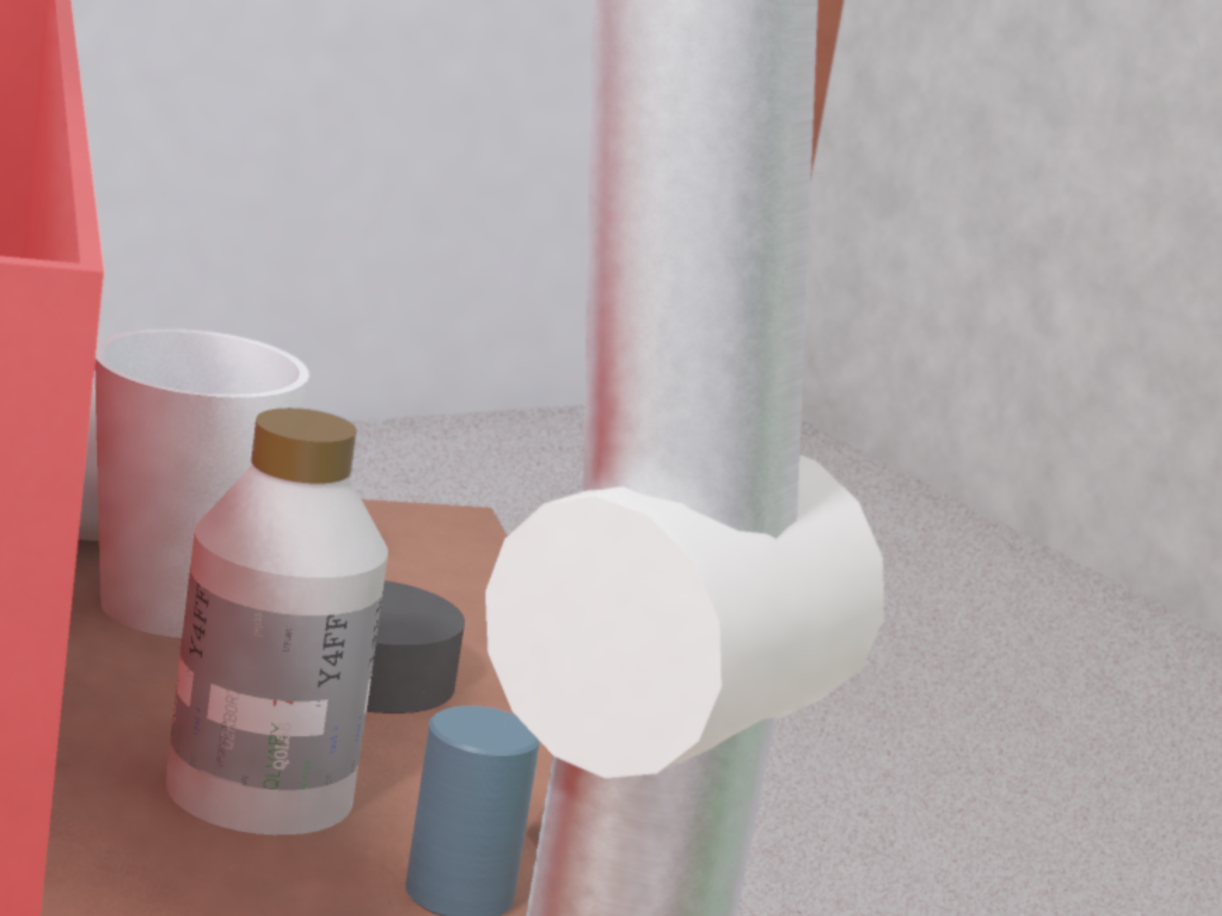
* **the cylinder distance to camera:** 0.815 meters
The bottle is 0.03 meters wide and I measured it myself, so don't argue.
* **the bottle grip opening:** 0.03 meters
